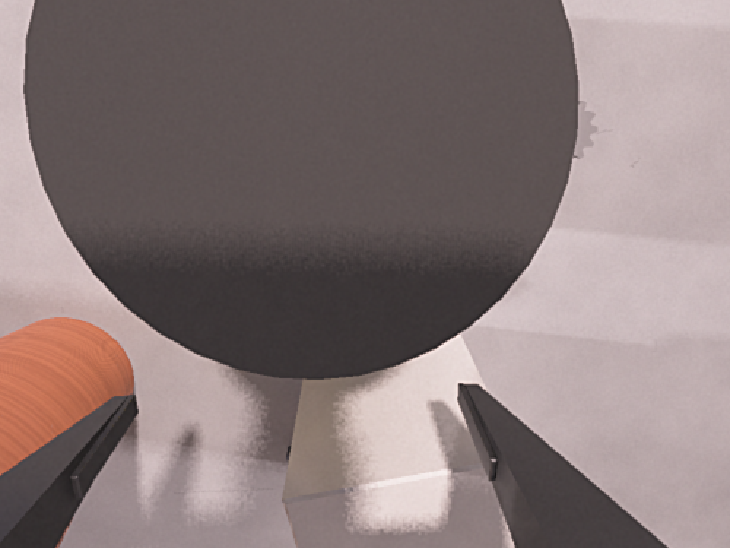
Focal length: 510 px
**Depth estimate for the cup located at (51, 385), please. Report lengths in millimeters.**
157

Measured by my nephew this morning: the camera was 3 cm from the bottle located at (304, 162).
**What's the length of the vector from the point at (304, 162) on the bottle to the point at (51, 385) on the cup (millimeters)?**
172

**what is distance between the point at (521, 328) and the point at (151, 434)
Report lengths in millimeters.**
170

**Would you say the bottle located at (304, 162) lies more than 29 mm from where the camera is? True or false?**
True.

